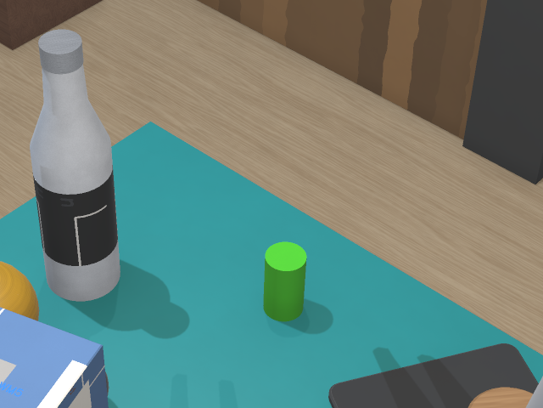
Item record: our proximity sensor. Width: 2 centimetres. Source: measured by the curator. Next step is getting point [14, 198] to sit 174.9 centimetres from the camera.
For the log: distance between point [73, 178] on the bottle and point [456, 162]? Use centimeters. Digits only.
145

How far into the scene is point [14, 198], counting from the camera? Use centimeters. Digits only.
219.1

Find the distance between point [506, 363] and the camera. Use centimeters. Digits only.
97.2

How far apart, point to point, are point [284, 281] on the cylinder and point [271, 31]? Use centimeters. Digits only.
162

